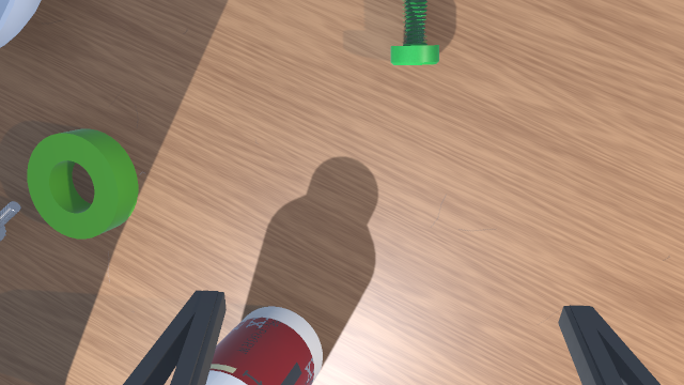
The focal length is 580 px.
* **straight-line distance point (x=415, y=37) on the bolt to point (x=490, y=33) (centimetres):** 3.7
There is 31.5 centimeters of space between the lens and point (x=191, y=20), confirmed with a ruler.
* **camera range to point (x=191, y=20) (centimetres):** 31.5
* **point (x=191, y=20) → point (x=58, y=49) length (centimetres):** 9.2
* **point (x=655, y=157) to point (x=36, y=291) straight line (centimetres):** 38.5
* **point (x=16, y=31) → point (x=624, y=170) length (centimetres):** 31.6
